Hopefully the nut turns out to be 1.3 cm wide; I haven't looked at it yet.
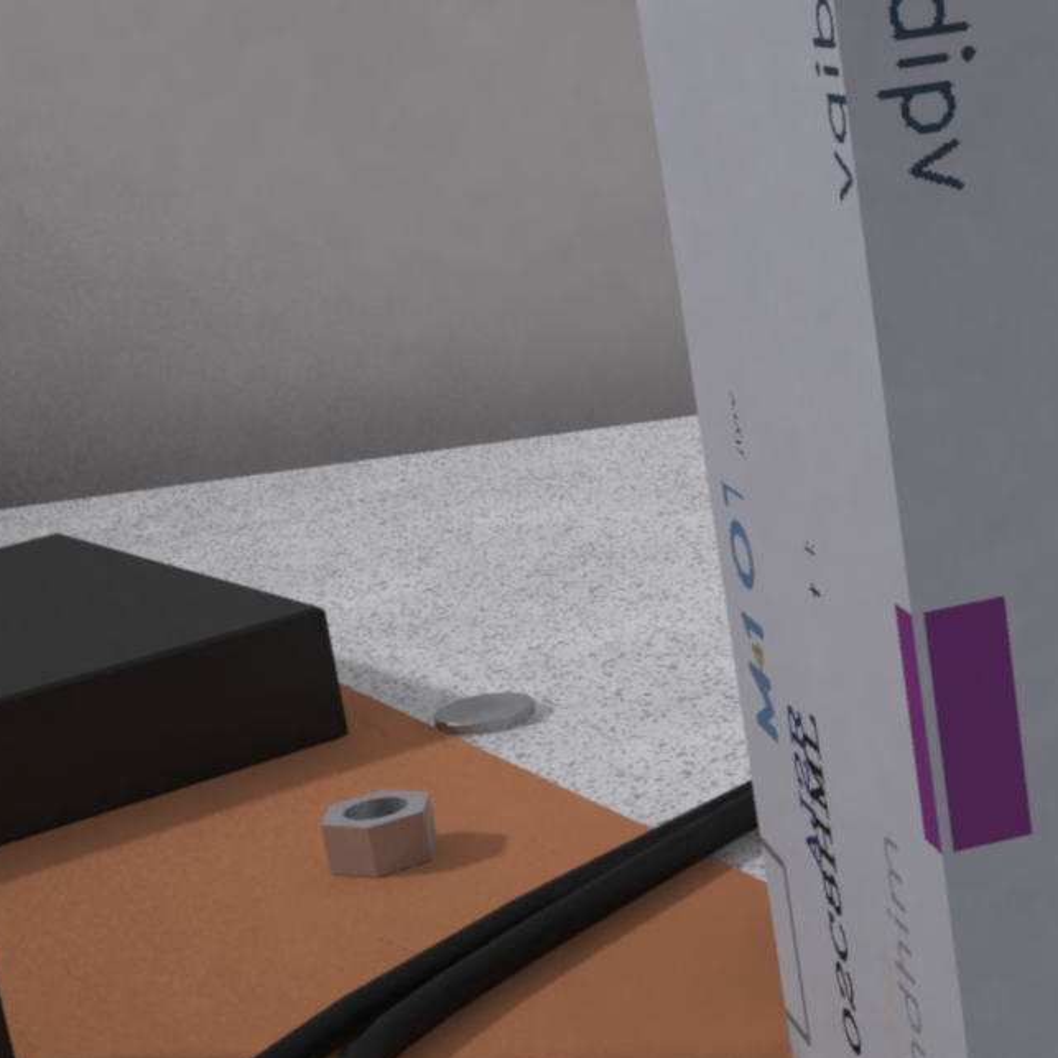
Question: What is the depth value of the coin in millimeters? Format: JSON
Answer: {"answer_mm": 506}

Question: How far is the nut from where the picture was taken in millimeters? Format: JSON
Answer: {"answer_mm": 431}

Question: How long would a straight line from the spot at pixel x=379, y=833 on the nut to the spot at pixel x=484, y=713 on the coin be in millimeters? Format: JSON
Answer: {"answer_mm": 77}

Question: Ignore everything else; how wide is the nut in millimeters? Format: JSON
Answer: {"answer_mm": 17}

